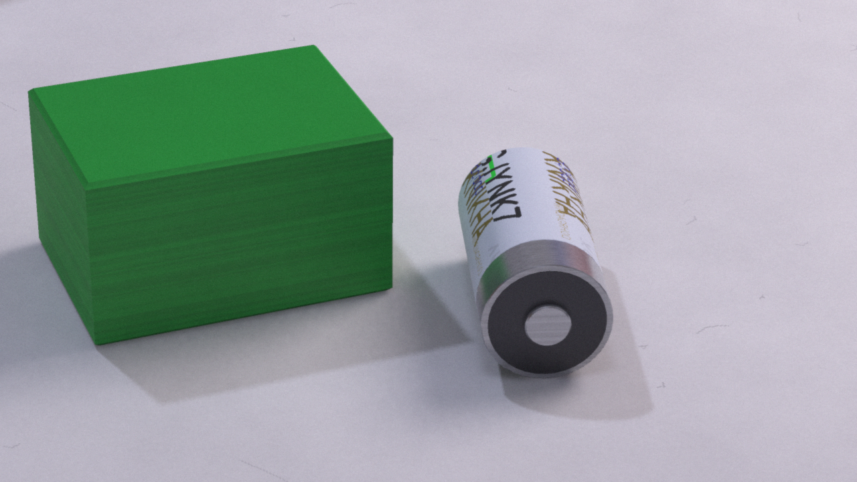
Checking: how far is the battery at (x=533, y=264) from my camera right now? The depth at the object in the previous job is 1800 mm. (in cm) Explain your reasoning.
Actual span ≈ 2.5 cm
Edge pixels: (471, 278), (594, 246)
Span in the image = sqrt((594 - 471)^2 + (278 - 246)^2) = 127 px
Focal length ≈ 2460 px
Distance = focal length * actual span / span in the image = 2460 * 2.5 / 127 = 48.4 cm
